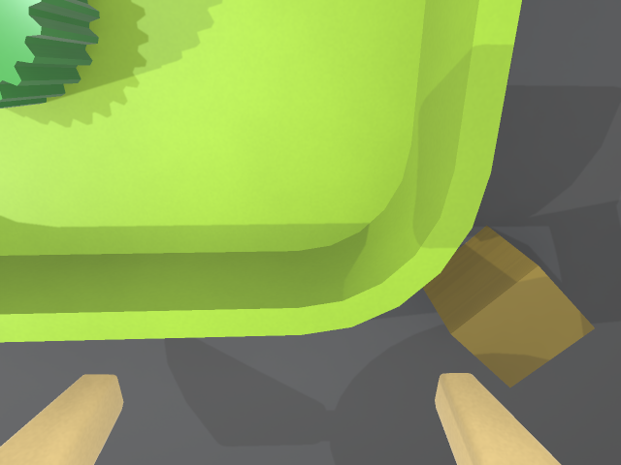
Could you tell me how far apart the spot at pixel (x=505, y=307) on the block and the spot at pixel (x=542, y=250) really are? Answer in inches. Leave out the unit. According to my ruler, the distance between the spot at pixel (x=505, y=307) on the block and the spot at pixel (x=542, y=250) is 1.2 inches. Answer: 1.2
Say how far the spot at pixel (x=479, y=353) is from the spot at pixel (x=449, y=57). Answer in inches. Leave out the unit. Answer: 2.4
